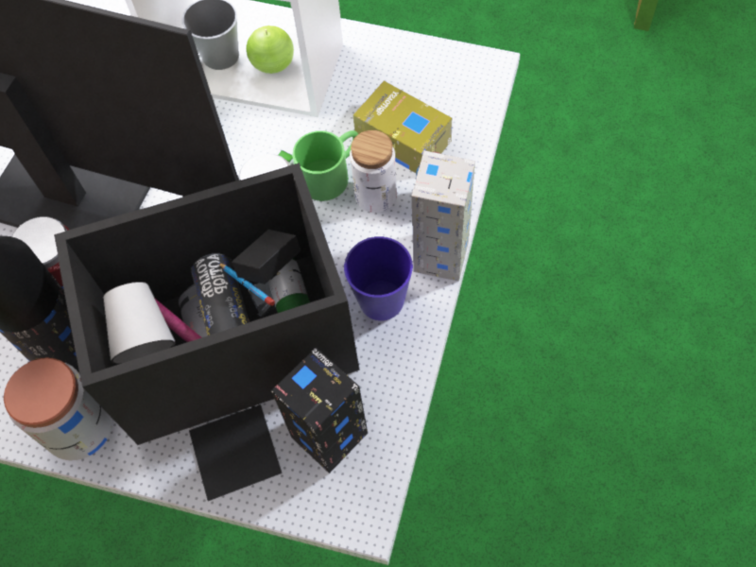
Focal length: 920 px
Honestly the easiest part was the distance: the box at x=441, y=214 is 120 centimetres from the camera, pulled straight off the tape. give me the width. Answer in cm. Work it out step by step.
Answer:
Depth: about 120.0 cm, as given
Opposite edges: (412, 213), (470, 218)
Apparent size = sqrt((470 - 412)^2 + (218 - 213)^2) = 58 px
Actual size = depth * apparent size / focal length = 120.0 * 58 / 920 = 7.6 cm
